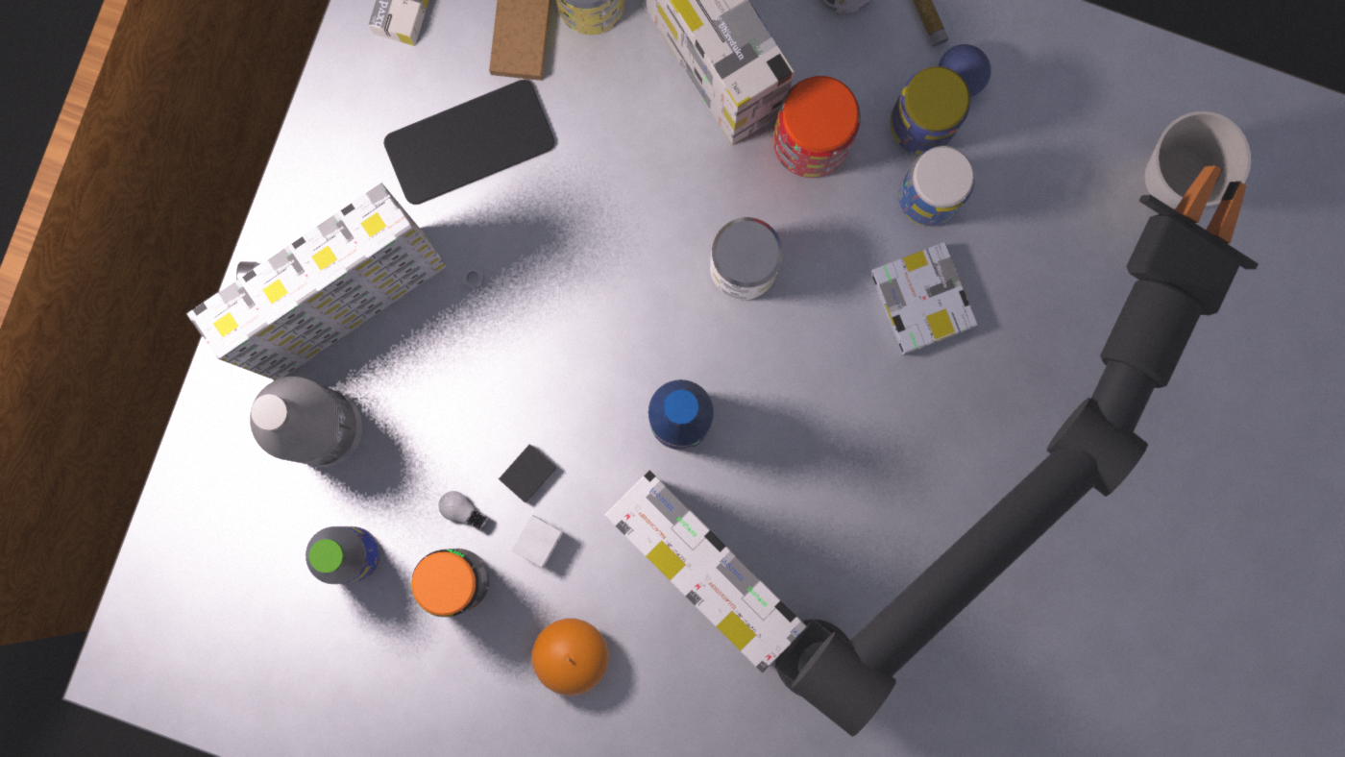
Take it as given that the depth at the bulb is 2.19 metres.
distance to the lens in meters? 2.19 metres
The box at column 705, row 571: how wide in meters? 0.05 metres
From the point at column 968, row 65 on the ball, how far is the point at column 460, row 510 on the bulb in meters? 0.65 metres
